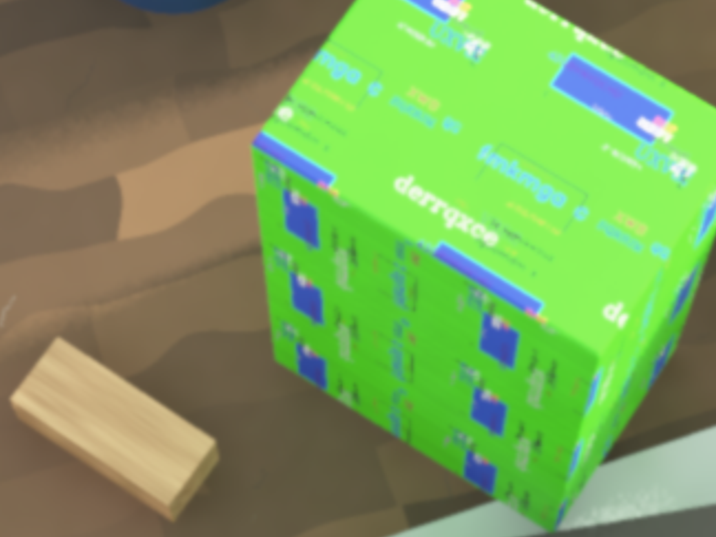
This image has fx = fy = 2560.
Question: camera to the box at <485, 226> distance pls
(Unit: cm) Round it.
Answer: 58 centimeters

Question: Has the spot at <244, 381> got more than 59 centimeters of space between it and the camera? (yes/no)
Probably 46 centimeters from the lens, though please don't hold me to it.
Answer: yes

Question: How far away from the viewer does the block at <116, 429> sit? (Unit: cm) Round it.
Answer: 71 centimeters

